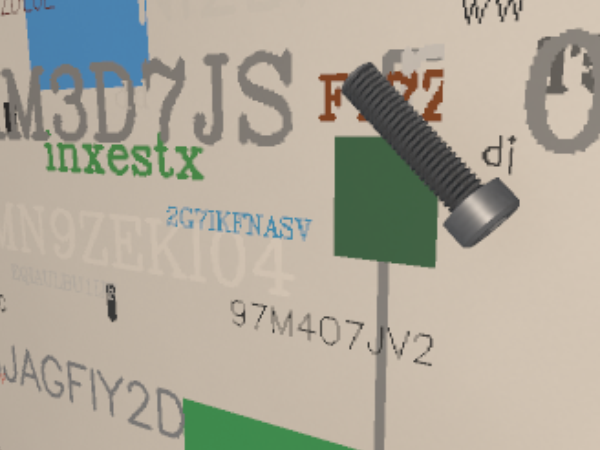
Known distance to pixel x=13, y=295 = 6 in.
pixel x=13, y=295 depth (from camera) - 6 in
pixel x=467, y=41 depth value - 3.5 in
